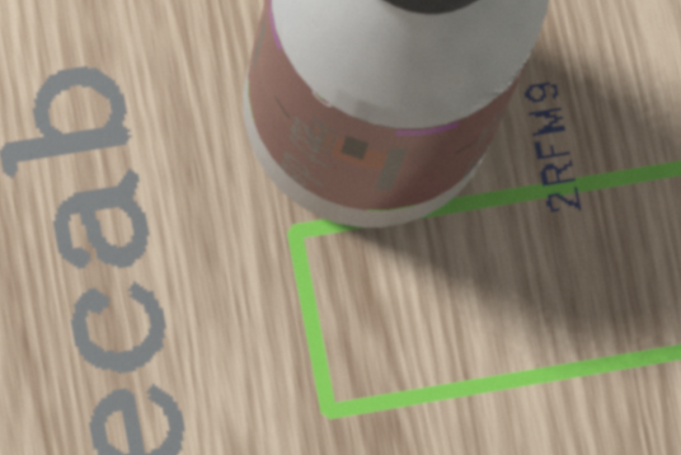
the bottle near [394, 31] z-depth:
1017 millimetres
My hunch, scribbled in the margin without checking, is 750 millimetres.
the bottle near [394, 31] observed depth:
1017 millimetres
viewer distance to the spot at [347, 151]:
1072 millimetres
